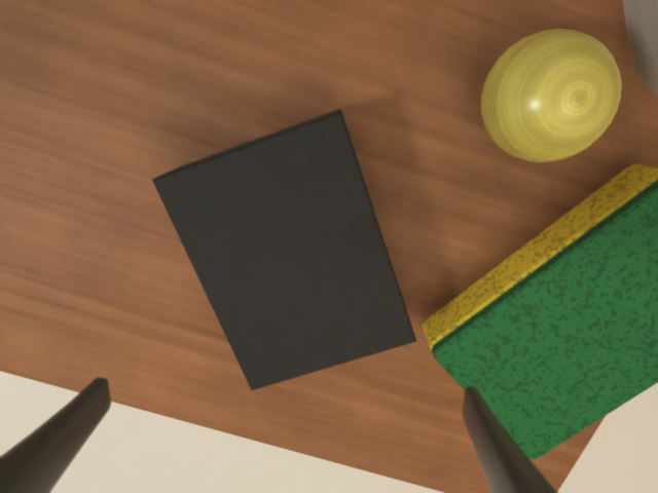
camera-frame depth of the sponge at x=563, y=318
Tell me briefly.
Looks like 6.9 in.
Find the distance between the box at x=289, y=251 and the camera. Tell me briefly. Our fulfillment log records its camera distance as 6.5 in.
According to the information above, 6.5 in.
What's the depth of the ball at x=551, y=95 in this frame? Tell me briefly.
The camera is 5.4 in from the ball at x=551, y=95.
